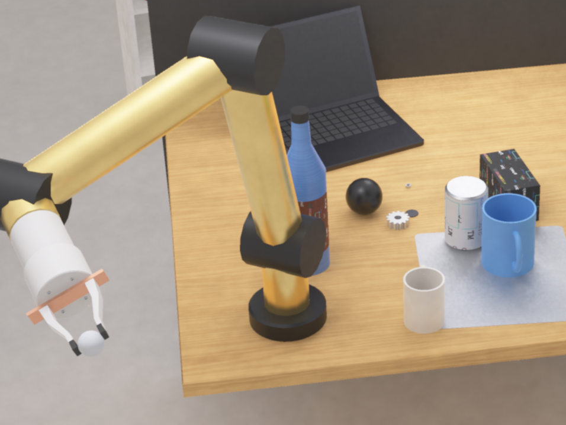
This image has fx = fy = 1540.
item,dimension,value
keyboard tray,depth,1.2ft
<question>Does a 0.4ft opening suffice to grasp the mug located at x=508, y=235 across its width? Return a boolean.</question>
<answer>true</answer>
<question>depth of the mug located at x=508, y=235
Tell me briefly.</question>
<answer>The z-distance from the camera to the mug located at x=508, y=235 is 8.4ft.</answer>
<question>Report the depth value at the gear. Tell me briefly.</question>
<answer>The camera sees the gear at a depth of 8.9ft.</answer>
